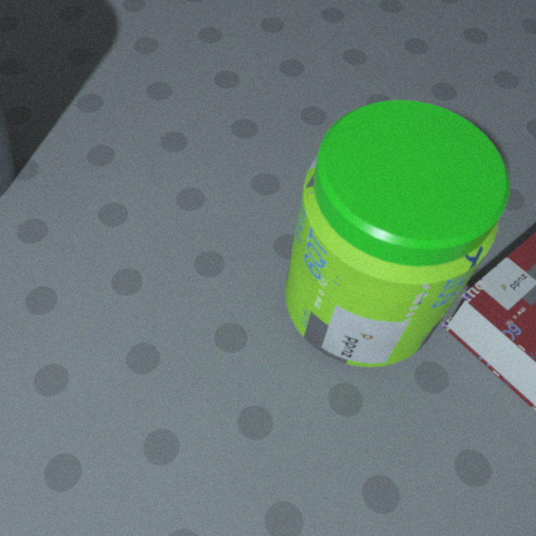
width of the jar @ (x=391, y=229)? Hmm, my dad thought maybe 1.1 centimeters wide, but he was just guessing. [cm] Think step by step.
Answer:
Depth ≈ 23.0 cm
Edges: (302, 193), (473, 272)
Span in pixels = √((473 − 302)² + (272 − 193)²) = 188 px
Focal length ≈ 630 px
True span = depth × span in pixels ÷ focal length = 23.0 × 188 ÷ 630 = 6.9 cm
